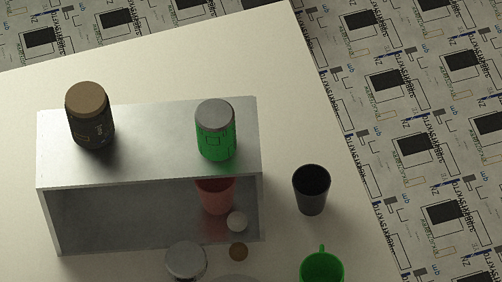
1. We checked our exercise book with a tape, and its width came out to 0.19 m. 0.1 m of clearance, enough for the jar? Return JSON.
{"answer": true}
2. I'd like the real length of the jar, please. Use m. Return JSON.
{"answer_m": 0.13}
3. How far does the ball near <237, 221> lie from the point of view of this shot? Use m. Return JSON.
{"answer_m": 2.77}
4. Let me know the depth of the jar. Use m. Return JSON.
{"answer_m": 2.51}
